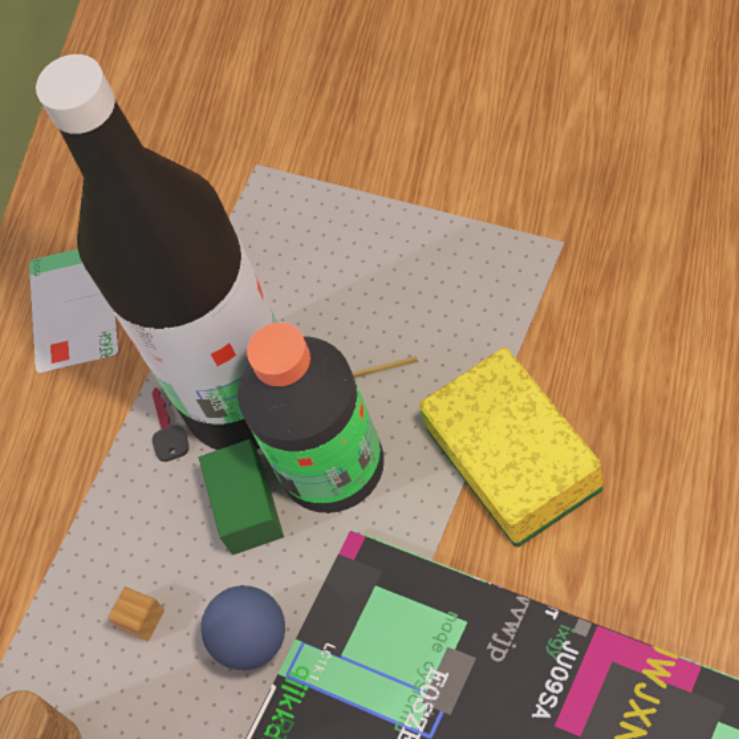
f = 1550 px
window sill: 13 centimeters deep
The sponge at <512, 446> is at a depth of 85.6 centimeters.
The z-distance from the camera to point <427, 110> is 102.3 centimeters.
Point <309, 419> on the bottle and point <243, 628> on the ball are 11.9 centimeters apart.
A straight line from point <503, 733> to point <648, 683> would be 8 centimeters long.
